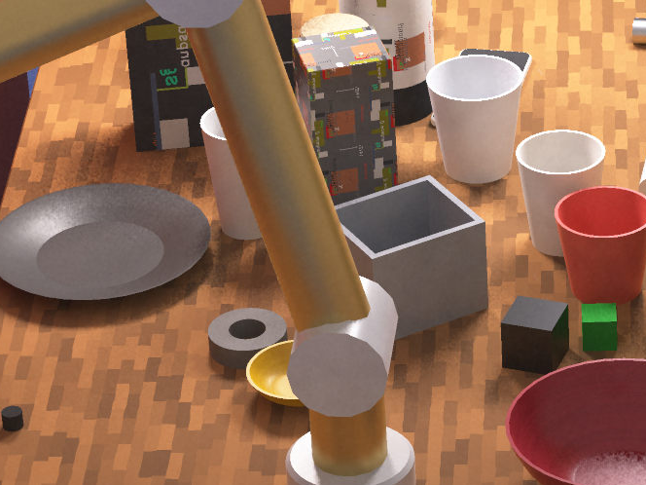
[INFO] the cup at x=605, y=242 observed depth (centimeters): 305
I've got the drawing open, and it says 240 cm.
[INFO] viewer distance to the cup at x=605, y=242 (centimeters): 240
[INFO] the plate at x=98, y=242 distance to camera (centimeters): 254
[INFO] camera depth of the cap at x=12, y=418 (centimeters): 234
